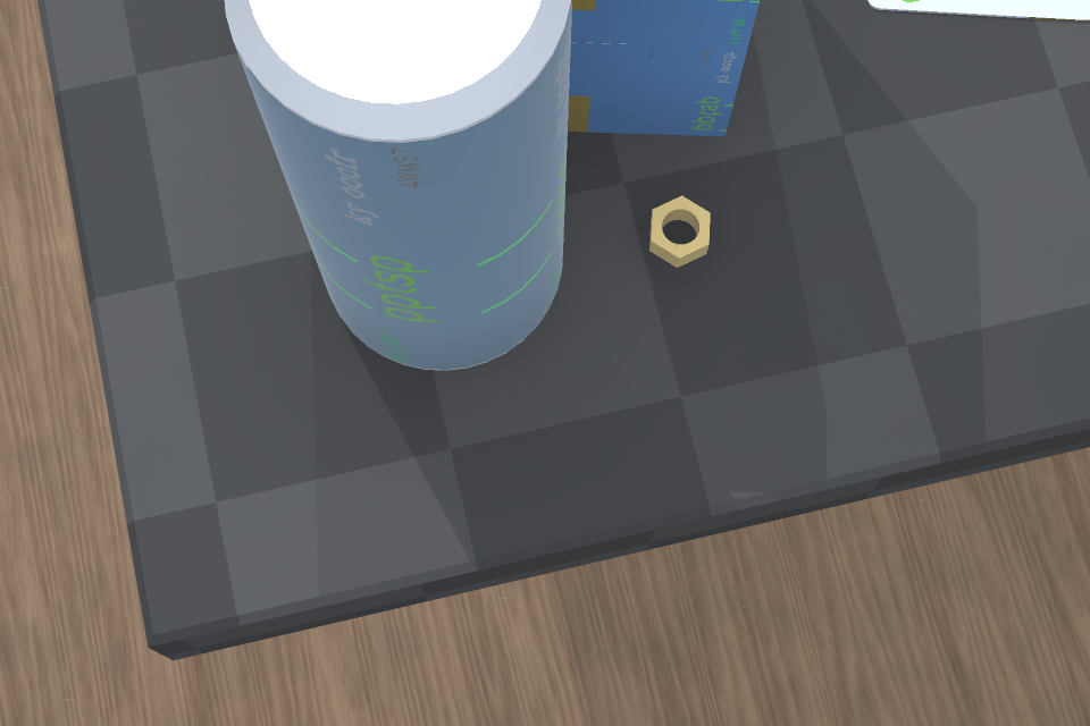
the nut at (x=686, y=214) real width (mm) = 13
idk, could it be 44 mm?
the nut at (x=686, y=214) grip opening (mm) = 13
